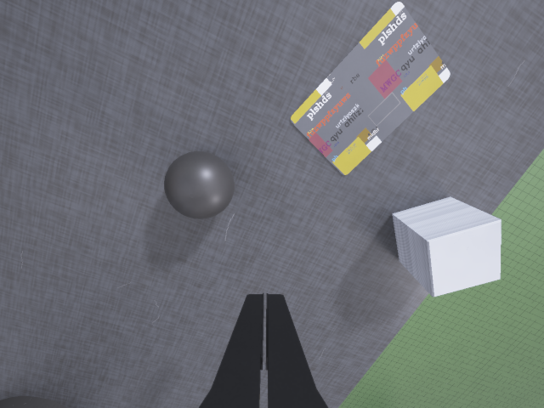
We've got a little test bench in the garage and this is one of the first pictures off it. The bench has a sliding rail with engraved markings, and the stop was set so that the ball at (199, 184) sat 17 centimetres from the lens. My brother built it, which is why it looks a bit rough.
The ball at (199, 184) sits 17 centimetres from the camera.
